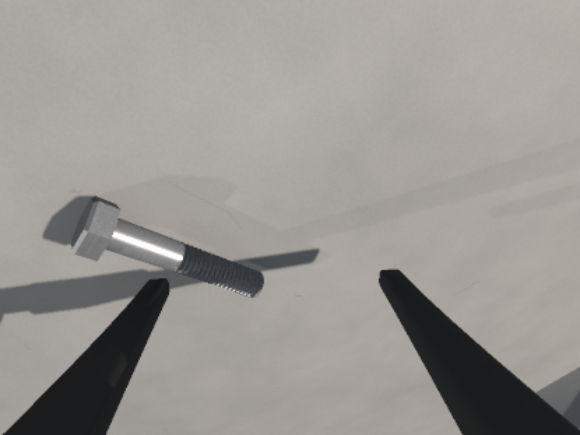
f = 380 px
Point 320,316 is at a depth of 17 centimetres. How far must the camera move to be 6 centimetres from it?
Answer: 11 centimetres
